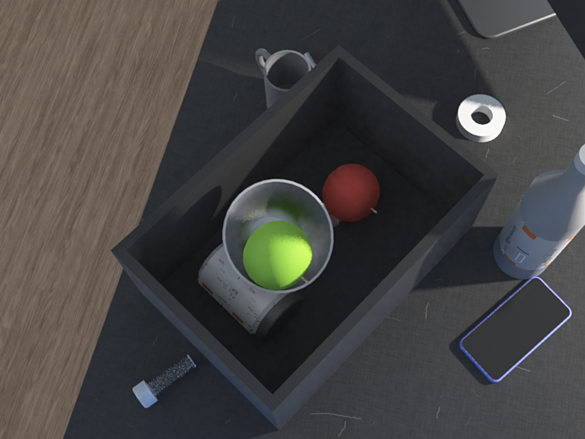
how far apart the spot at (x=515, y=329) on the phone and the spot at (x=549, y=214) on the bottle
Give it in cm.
approx. 21cm
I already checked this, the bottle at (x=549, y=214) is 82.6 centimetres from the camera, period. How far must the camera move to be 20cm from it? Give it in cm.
62.6cm
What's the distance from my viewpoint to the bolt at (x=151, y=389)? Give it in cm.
approx. 93.6cm
